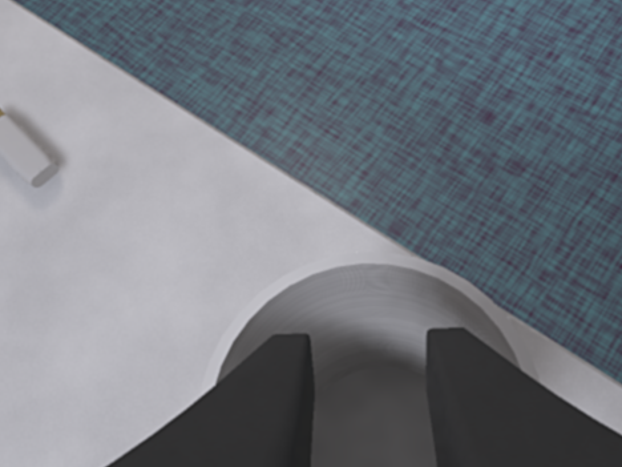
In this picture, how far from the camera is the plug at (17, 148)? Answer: Approximately 32 cm.
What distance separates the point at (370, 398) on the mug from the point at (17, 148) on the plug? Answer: Approximately 20 cm.
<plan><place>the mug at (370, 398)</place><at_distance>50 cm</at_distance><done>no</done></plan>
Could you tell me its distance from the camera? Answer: Approximately 25 cm.
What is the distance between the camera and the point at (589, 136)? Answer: Approximately 97 cm.
